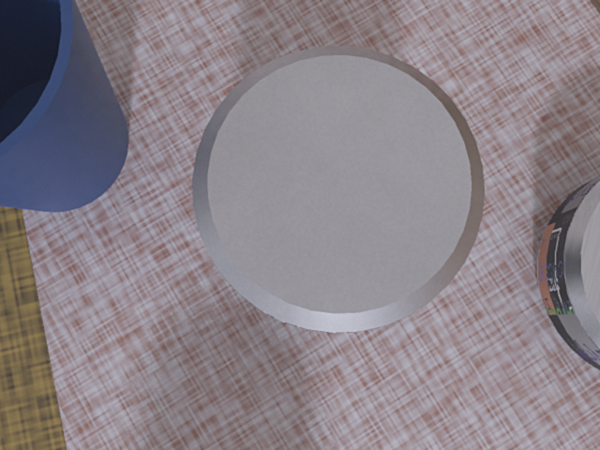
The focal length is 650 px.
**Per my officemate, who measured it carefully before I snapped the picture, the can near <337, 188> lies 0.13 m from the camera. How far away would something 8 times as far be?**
1.04 m

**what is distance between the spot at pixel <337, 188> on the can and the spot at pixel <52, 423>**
0.159 m

